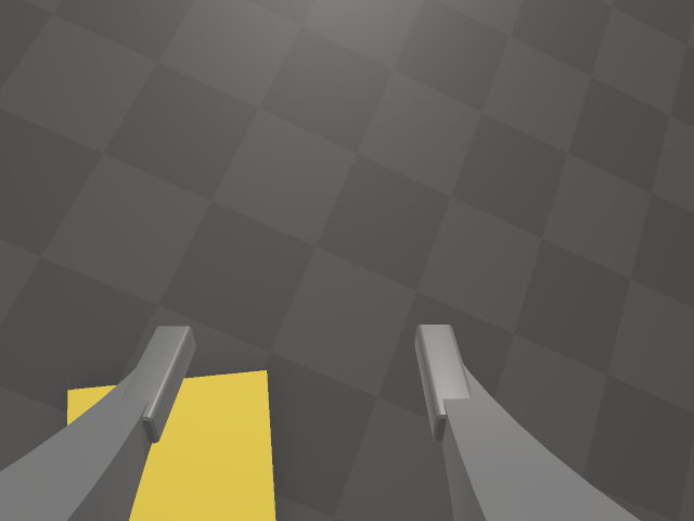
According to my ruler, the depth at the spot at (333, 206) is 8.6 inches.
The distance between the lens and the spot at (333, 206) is 8.6 inches.
